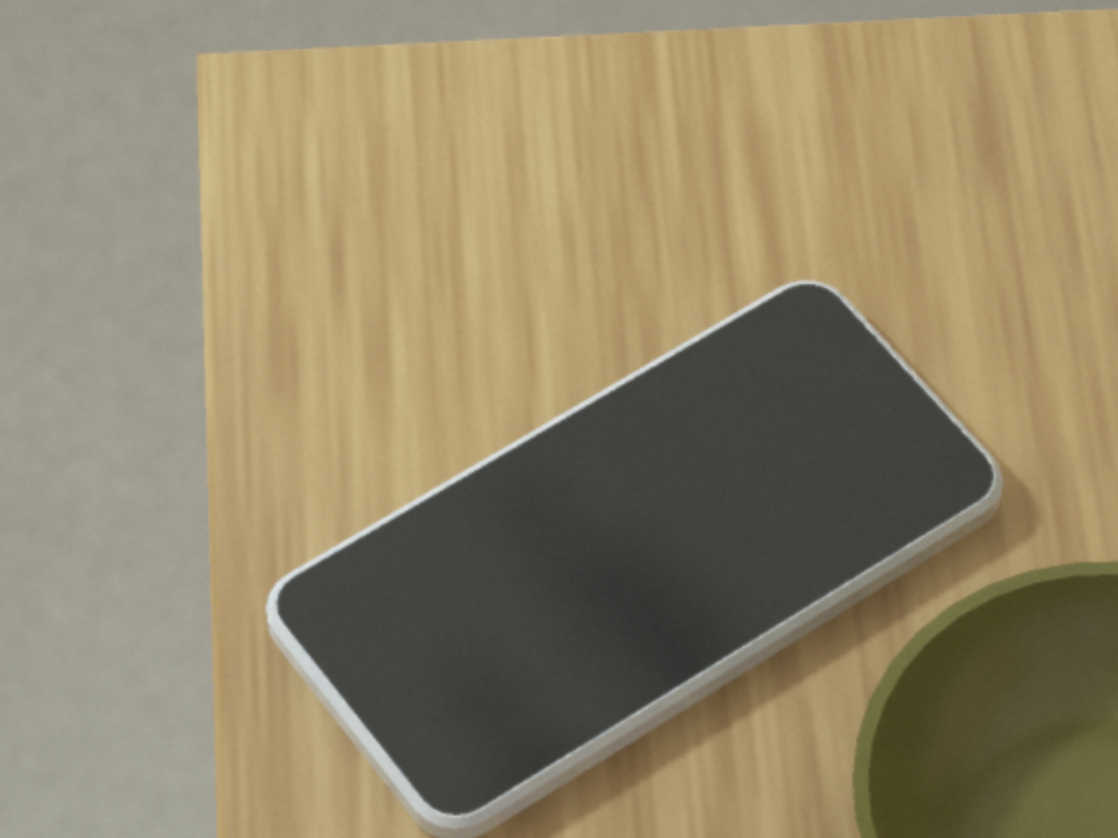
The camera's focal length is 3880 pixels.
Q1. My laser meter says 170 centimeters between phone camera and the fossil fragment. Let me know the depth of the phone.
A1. about 77.8 centimeters

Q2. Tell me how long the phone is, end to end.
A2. about 14.3 centimeters

